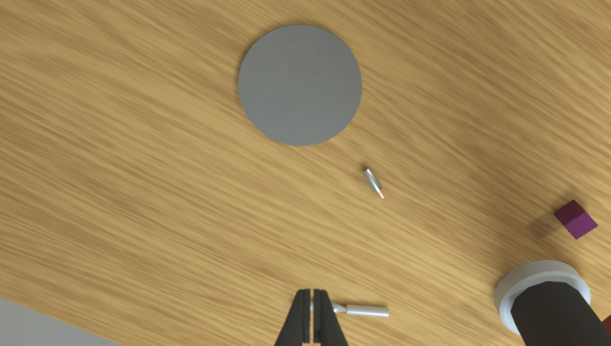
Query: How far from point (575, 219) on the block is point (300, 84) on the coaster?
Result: I'd say 27.5 centimeters.
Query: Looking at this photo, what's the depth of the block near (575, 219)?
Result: Roughly 39.9 centimeters from the viewpoint.
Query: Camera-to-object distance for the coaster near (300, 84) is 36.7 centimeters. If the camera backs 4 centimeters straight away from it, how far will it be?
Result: That comes to 40.7 centimeters.
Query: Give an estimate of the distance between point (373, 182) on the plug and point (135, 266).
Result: Straight line: 26.5 centimeters.
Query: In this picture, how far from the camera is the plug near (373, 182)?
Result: It's 40 centimeters away.
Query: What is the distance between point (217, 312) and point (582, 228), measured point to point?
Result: I get 37.6 centimeters.
